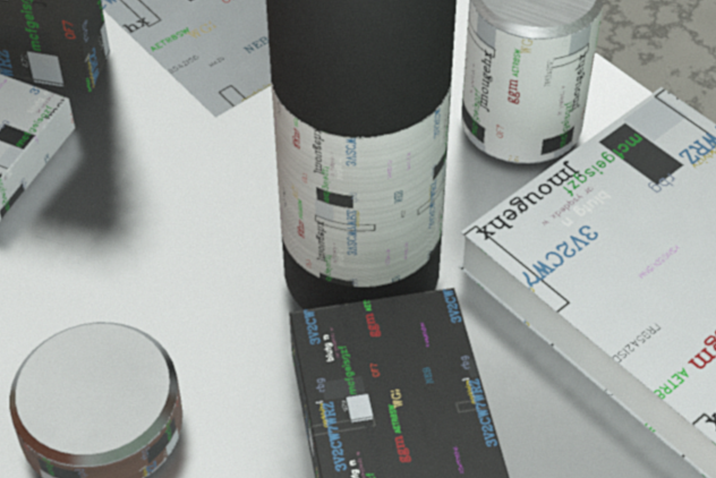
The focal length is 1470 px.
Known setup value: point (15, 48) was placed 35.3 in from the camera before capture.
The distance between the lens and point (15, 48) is 35.3 in.
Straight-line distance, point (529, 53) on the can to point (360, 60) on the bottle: 7.3 in.
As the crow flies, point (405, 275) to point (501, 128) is 5.1 in.
